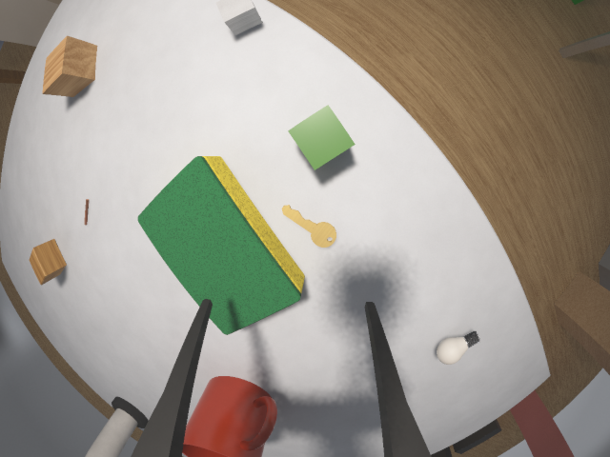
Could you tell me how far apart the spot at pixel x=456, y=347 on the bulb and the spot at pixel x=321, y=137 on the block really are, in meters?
0.208
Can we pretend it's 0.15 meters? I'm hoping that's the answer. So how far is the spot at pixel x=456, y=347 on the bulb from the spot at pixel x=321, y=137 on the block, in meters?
0.208
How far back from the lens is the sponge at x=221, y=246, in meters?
0.15
